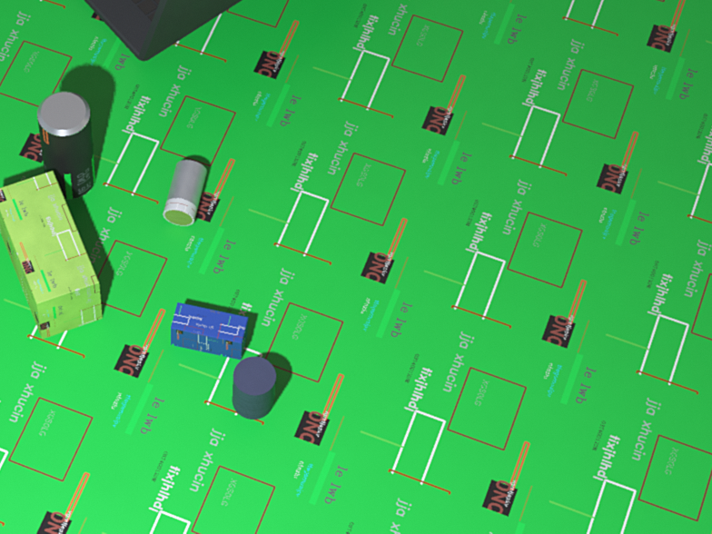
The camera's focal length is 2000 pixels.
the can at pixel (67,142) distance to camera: 1.99 m.
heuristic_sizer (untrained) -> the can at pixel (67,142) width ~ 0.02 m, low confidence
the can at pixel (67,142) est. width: 0.05 m.
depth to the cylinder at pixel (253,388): 1.92 m.
